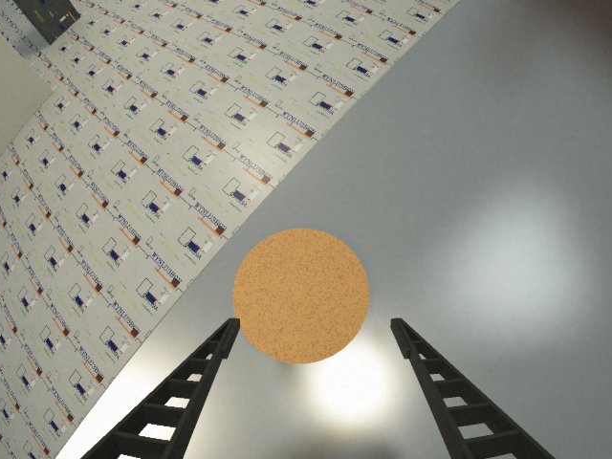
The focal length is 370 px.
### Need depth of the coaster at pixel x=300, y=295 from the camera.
About 24 cm.

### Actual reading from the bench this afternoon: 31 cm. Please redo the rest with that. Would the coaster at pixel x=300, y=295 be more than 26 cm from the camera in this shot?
Yes.

